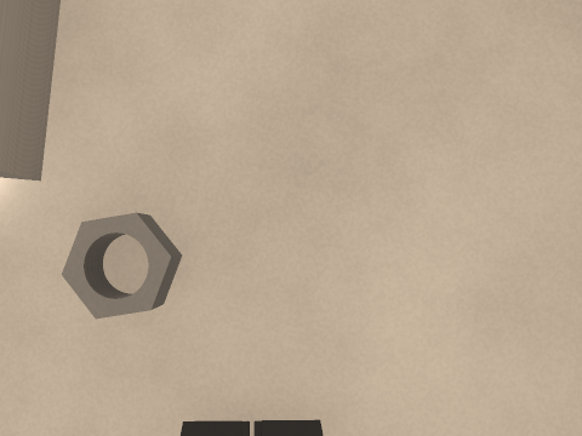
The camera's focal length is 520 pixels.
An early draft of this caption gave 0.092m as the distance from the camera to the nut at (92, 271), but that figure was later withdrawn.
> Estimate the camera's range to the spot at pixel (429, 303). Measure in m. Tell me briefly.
It's roughly 0.11m from the lens.
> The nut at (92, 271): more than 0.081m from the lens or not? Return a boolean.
True
